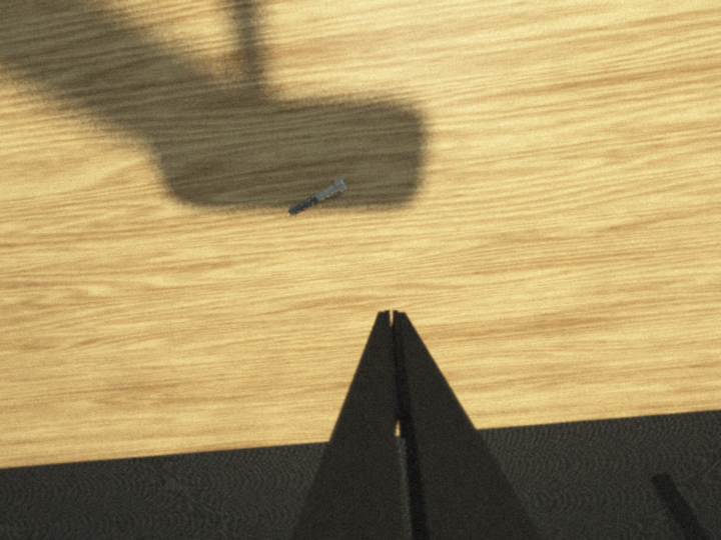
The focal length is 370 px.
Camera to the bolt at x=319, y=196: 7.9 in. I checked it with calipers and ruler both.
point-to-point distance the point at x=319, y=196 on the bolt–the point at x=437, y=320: 5.1 in
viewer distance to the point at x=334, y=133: 7.3 in
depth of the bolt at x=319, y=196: 7.9 in
